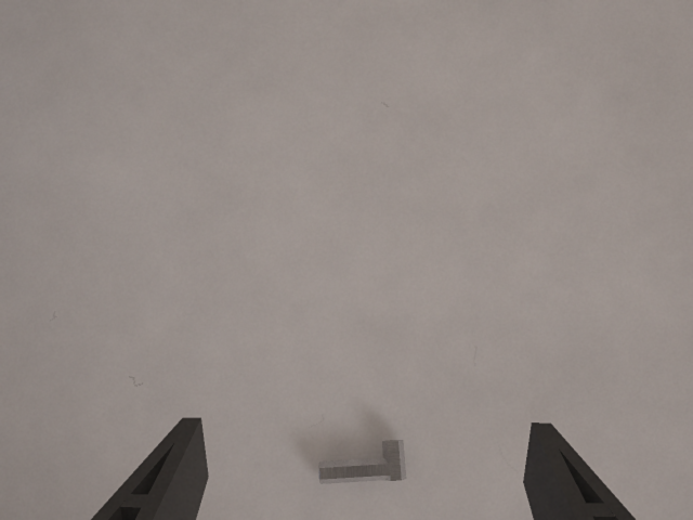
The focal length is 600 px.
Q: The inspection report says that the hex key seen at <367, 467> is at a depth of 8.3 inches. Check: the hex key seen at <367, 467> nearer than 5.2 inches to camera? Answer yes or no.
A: no
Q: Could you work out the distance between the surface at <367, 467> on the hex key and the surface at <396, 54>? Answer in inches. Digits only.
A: 6.6
